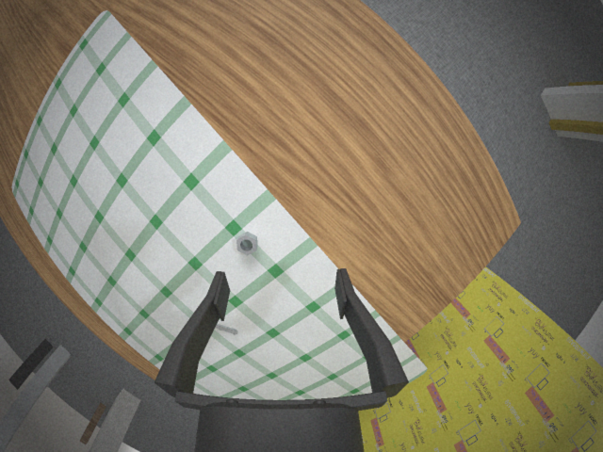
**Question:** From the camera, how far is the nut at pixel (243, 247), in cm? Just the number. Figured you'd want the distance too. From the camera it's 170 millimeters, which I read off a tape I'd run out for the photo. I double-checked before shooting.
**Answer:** 17

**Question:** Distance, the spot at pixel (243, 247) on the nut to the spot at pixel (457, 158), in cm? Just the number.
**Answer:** 17.4

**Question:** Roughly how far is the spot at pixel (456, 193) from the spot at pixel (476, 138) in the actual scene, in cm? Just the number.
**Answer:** 4.9

